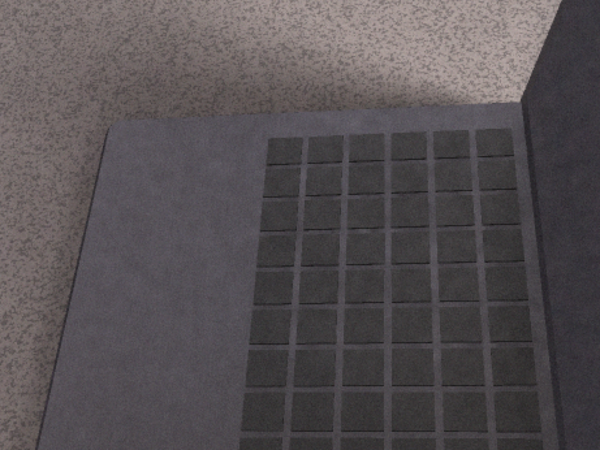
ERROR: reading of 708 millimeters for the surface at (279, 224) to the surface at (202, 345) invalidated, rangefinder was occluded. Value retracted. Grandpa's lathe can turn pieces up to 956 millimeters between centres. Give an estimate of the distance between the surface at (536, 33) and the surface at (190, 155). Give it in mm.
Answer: 186 millimeters
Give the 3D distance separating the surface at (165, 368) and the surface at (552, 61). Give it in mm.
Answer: 205 millimeters
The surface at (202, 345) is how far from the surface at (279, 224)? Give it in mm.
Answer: 66 millimeters
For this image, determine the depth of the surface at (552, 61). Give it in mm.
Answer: 448 millimeters
